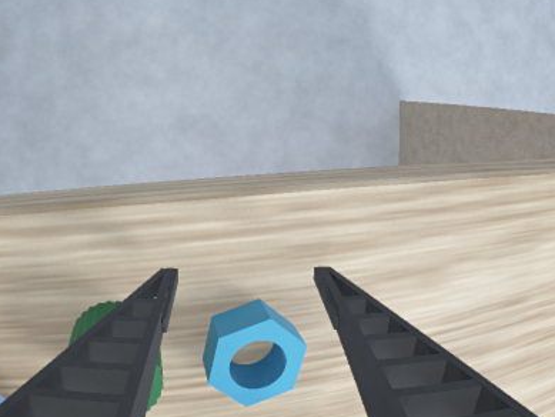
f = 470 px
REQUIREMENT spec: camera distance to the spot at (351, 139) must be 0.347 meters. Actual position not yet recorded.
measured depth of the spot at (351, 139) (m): 1.01
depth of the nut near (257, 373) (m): 0.168
